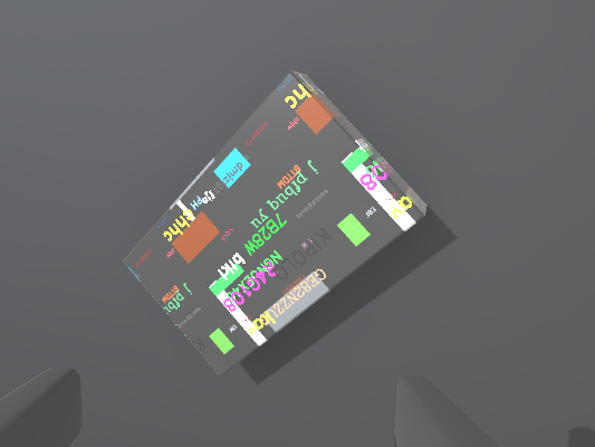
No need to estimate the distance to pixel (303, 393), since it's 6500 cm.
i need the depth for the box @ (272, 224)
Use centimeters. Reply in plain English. I'd estimate 17.8 cm.
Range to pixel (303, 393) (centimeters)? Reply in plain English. About 22 cm, going by the photo. Is 6500 cm a typo?
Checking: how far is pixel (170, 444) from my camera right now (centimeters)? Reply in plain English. Somewhere near 25.7 cm.
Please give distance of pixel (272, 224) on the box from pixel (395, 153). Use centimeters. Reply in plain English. Roughly 5.8 cm.
